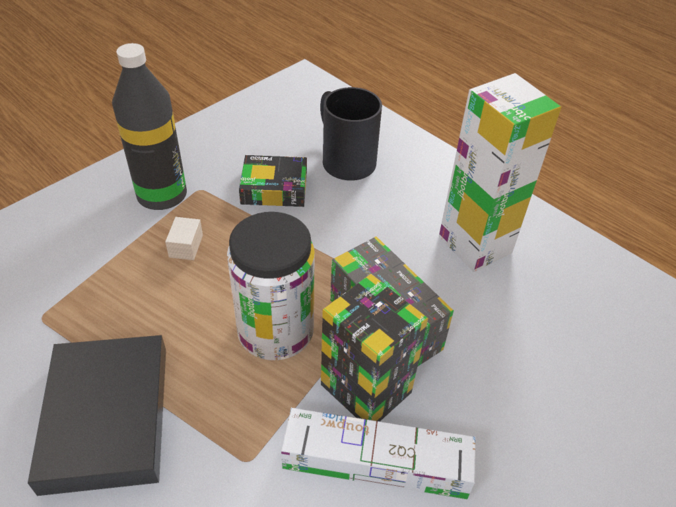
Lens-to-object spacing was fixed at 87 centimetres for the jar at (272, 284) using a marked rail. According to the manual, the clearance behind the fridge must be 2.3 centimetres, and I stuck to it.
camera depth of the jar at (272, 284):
87 centimetres
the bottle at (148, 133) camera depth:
109 centimetres
